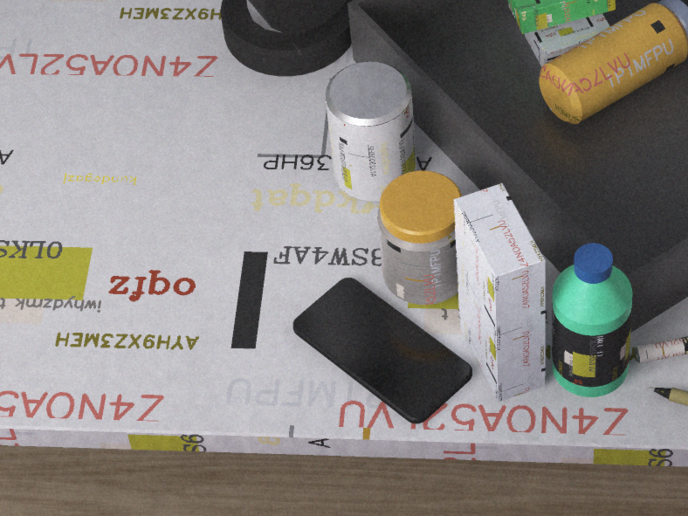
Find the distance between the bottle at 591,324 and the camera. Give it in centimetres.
Roughly 173 cm.
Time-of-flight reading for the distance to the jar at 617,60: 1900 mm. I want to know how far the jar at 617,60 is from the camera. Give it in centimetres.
The stated value is 190 cm.
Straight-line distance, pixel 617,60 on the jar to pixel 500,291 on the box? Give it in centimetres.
Straight line: 34 cm.
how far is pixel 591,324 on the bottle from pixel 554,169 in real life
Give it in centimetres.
It comes to 25 cm.
